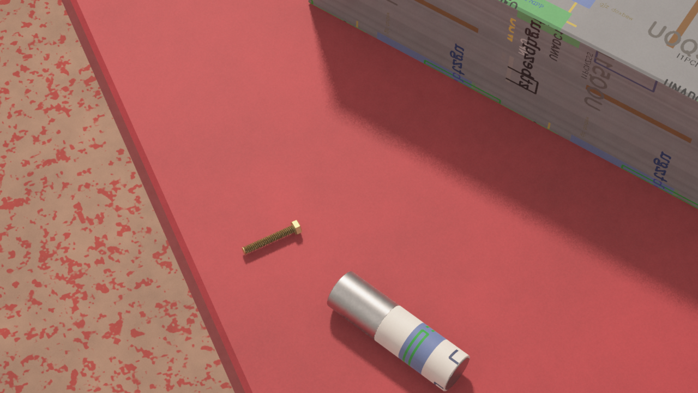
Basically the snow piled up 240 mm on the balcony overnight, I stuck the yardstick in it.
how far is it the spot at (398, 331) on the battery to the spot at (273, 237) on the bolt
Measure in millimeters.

60

